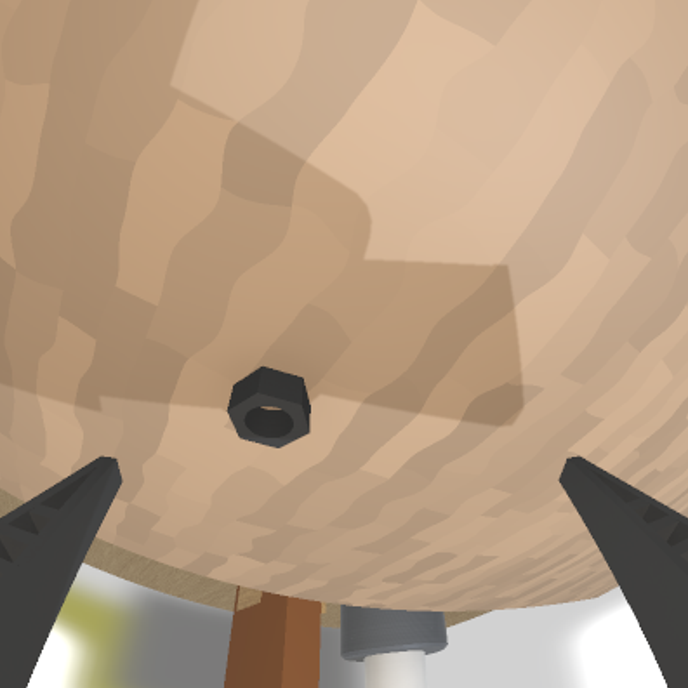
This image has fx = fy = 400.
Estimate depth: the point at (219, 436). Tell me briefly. Around 9.9 centimetres.
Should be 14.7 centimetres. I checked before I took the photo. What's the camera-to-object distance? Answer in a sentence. It's 14.7 centimetres away.
